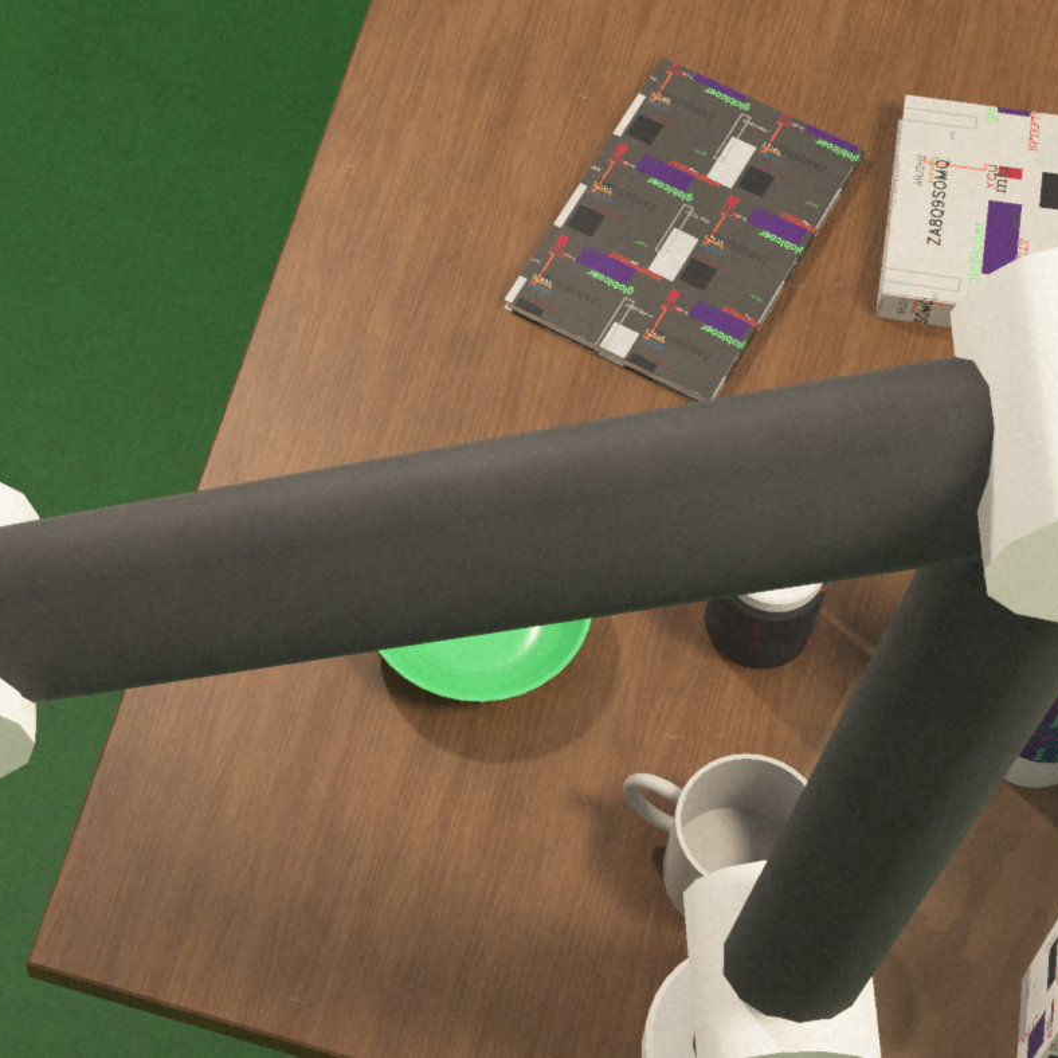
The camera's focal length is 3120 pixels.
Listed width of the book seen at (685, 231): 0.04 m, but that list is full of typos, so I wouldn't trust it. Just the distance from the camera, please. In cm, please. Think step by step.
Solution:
True size ≈ 15.8 cm
Endpoints: (588, 170), (781, 288)
Size in pixels = √((781 - 588)² + (288 - 170)²) = 226 px
Depth = focal length · true size / size in pixels = 3120 · 15.8 / 226 = 218.1 cm
